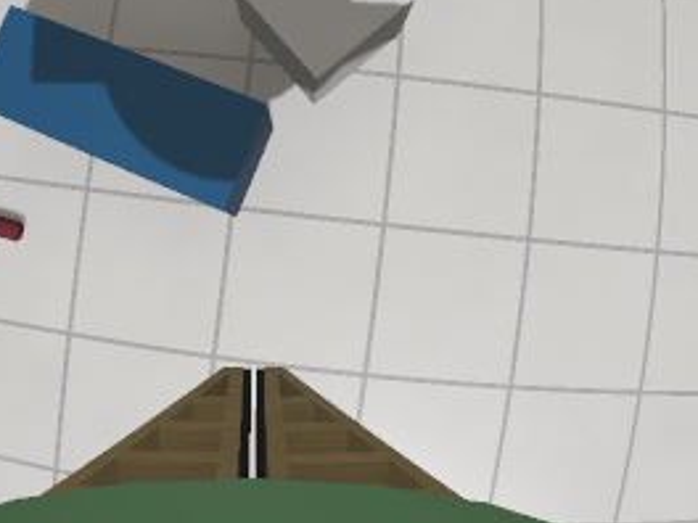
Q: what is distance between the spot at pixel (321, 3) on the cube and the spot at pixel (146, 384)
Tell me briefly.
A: They're about 144 millimeters apart.
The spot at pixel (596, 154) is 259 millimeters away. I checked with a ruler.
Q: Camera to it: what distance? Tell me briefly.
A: It's 259 millimeters, as stated.
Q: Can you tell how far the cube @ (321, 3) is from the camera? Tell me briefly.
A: That's 211 millimeters.
